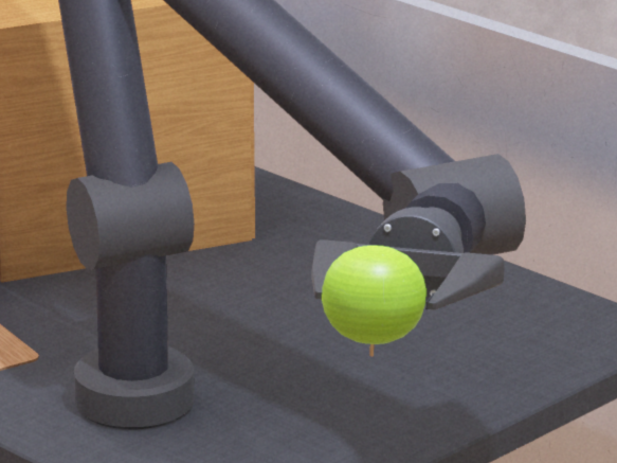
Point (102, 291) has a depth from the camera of 2.5 m.
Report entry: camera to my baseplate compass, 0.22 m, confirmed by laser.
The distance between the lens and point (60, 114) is 2.8 m.
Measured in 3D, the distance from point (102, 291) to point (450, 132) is 0.6 m.
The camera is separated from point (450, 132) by 3 m.
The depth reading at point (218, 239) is 2.9 m.
